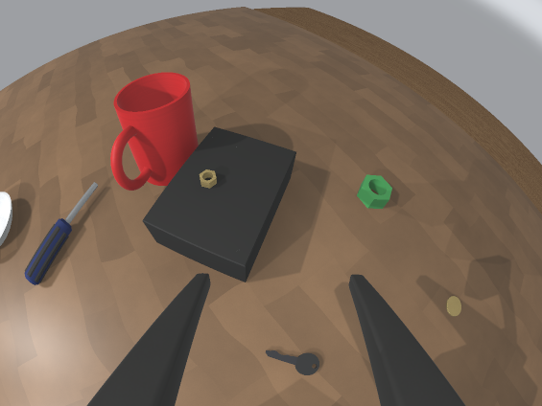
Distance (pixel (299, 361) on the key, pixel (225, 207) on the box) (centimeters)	13
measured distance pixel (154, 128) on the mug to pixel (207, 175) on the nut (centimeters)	5.9
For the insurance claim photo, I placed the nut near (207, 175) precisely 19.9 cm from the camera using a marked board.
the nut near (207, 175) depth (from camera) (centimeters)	19.9
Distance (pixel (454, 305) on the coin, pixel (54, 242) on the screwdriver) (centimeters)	39.4
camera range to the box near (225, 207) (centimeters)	18.7
